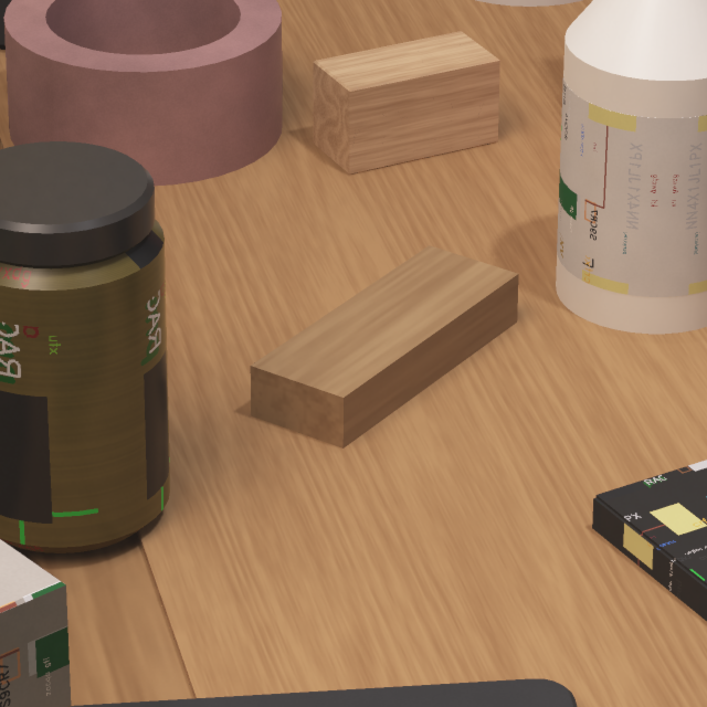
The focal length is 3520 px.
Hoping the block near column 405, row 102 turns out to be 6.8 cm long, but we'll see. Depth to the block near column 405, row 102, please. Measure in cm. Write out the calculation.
Physical span ≈ 7.4 cm
Endpoints: (314, 121), (499, 83)
Span in pixels = √((499 − 314)² + (121 − 83)²) = 189 px
Distance = focal length × physical span / span in pixels = 3520 × 7.4 / 189 = 137.8 cm
